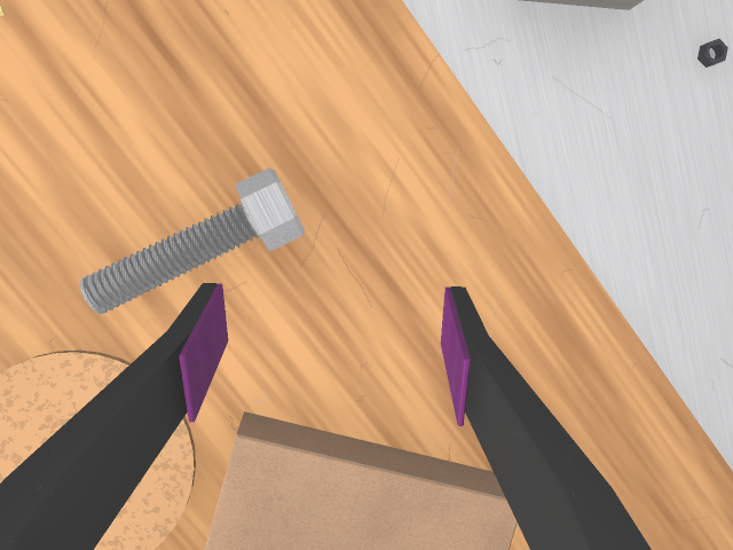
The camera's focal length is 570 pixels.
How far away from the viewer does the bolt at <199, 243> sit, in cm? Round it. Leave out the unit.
21

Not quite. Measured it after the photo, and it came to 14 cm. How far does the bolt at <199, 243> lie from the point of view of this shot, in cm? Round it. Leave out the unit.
14

